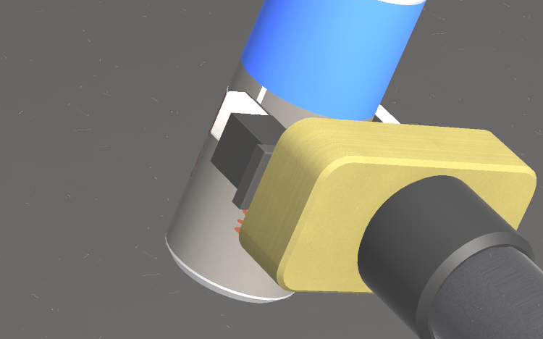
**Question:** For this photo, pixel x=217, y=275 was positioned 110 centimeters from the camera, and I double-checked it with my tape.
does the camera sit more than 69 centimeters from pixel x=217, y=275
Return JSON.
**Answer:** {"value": true}

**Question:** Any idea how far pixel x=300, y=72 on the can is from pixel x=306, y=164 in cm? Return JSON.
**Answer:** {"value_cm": 6}

